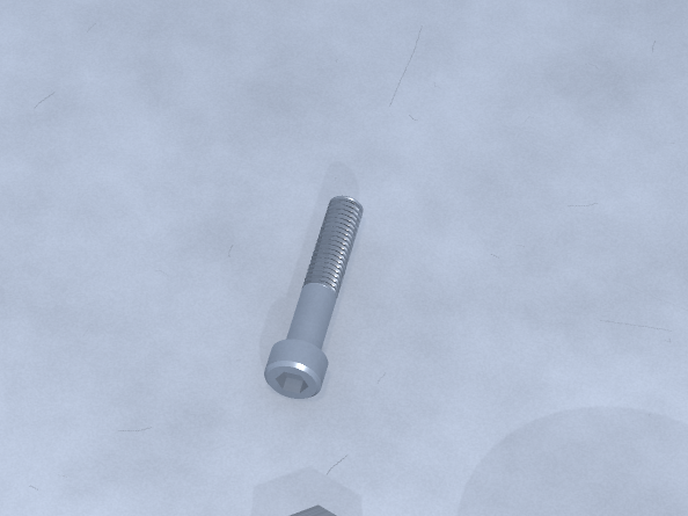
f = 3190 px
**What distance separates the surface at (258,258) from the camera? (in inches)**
40.9 inches

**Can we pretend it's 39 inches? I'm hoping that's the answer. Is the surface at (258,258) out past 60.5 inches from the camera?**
Nope

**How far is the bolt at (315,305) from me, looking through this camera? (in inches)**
39.8 inches

